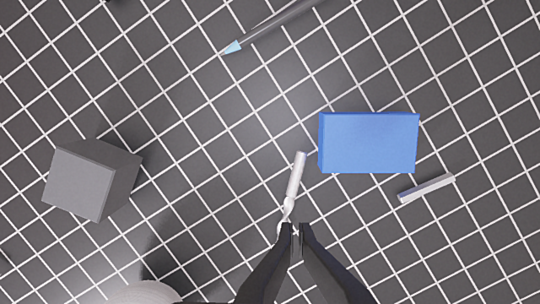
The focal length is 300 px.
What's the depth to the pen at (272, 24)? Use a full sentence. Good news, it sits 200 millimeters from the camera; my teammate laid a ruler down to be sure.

Relative to the camera, the pen at (272, 24) sits at a depth of 200 millimeters.

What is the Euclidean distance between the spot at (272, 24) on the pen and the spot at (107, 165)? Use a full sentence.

The direct distance between the spot at (272, 24) on the pen and the spot at (107, 165) works out to 143 millimeters.

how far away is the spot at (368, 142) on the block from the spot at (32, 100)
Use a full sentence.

Measured point to point, the spot at (368, 142) on the block and the spot at (32, 100) are 248 millimeters apart.

